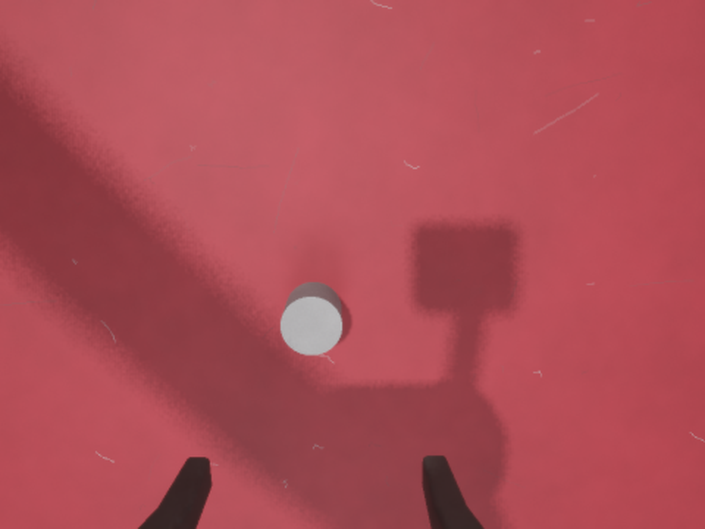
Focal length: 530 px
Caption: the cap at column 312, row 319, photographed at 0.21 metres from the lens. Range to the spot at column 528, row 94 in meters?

about 0.22 metres

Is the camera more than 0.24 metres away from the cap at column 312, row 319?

nope

